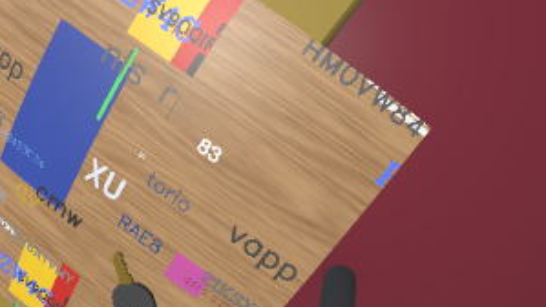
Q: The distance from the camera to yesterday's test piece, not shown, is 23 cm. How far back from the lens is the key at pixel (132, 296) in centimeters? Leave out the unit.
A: 26
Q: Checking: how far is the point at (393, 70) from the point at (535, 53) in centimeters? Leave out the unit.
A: 36.8
